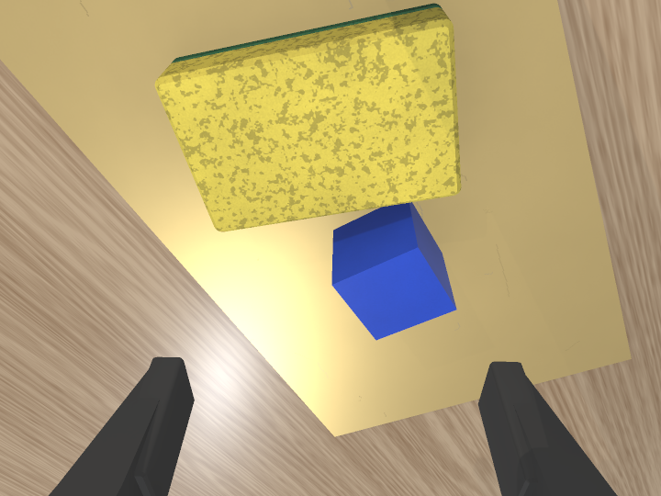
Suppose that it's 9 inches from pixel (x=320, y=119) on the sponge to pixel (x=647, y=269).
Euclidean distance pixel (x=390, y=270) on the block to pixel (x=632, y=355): 9 inches
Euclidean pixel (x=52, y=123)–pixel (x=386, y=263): 7 inches
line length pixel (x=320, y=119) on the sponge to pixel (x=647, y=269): 9 inches
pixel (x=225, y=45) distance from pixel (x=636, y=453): 18 inches
